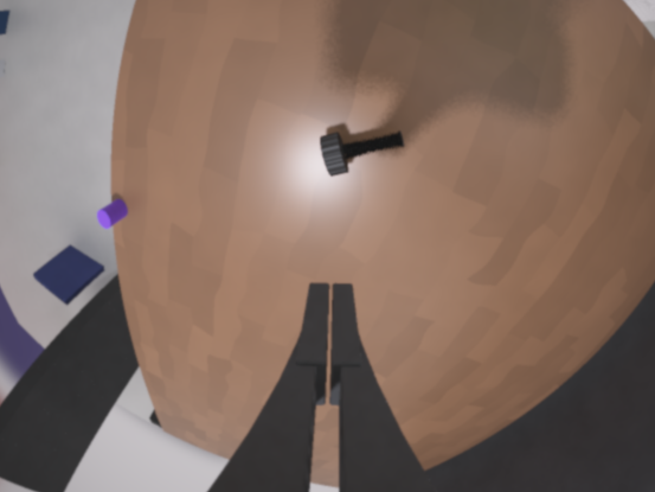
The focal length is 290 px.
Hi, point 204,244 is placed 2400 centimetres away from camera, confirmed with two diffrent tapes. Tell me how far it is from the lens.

2400 centimetres can't be right. It looks like about 25.7 centimetres.

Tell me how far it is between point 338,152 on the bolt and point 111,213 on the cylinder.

Looks like 22.9 centimetres.

